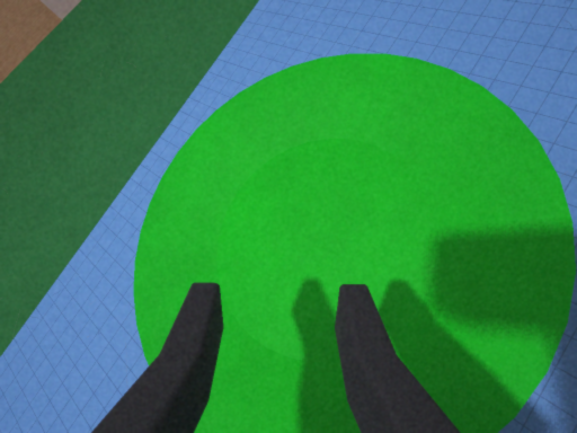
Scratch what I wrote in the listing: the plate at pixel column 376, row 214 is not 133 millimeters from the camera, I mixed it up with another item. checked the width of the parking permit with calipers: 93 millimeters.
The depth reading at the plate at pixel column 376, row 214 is 193 millimeters.
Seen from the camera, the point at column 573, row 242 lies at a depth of 139 millimeters.
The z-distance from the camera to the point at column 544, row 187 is 151 millimeters.
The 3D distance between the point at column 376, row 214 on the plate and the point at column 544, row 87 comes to 114 millimeters.
